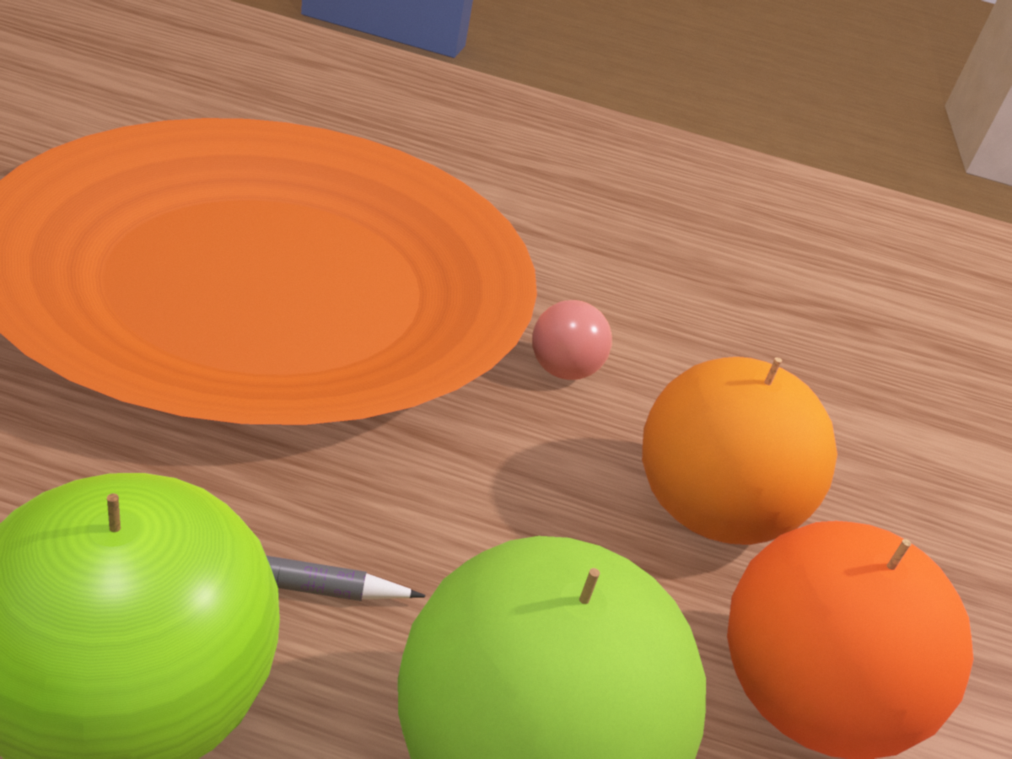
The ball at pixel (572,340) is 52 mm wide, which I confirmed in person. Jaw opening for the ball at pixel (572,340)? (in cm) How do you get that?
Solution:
True size = 5.2 cm (as stated)
No estimate is needed, so the answer is 5.2 cm.
